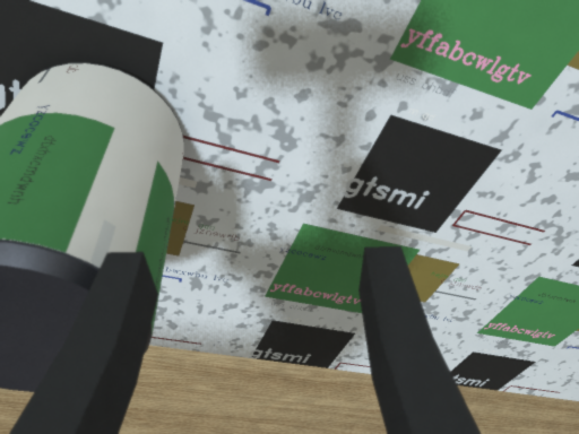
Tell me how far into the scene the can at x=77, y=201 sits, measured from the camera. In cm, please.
13
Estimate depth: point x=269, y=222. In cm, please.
26
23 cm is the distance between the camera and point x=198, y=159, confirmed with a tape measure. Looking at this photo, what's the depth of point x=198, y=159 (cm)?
23
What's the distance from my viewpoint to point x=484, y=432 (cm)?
228
